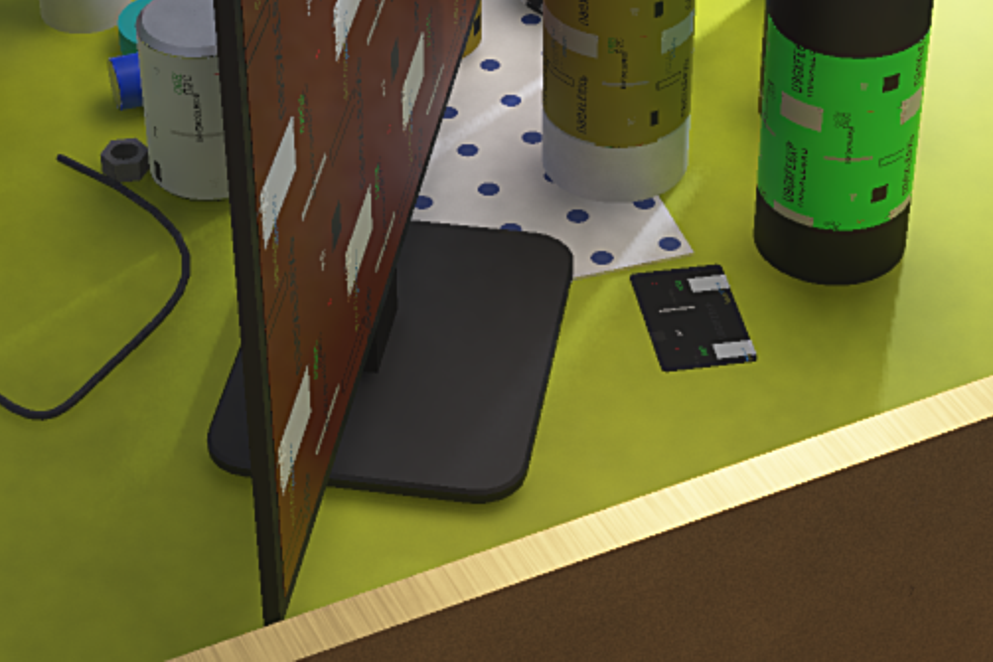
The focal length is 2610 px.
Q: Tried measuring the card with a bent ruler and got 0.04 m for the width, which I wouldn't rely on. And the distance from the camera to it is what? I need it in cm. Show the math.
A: True span ≈ 5.5 cm
Endpoints: (648, 333), (736, 302)
Span in the image = √((736 − 648)² + (333 − 302)²) = 93 px
Distance = focal length × true span ÷ span in the image = 2610 × 5.5 ÷ 93 = 154.4 cm
